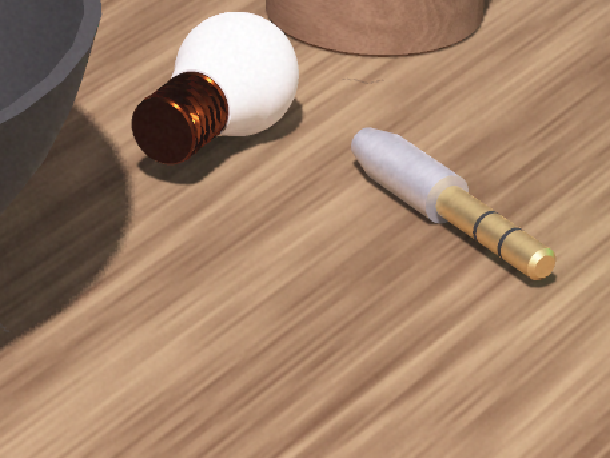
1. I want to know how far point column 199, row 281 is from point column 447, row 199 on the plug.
2 inches
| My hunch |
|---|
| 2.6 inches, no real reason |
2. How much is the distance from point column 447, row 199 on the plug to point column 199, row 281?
2 inches
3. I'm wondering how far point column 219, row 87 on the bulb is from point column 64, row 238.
1.7 inches
